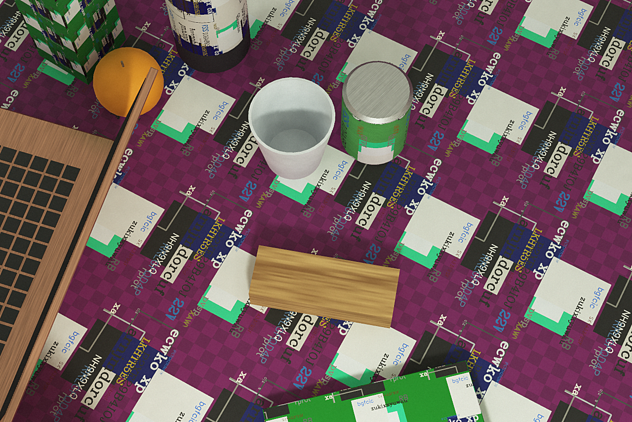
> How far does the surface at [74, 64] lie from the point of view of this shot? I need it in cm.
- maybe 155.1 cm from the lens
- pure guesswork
Approx. 126.4 cm
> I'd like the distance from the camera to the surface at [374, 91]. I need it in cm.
Approx. 116.8 cm
